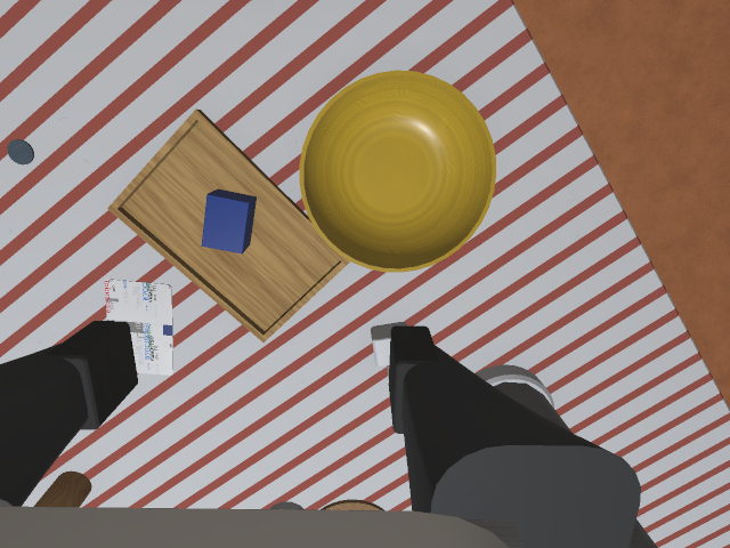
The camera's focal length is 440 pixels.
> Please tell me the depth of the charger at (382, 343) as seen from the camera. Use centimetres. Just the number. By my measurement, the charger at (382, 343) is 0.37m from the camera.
37
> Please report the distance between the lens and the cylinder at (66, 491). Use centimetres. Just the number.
40.9
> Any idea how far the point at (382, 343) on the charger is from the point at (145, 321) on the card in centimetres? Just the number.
20.7
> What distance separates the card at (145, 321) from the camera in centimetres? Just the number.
38.5
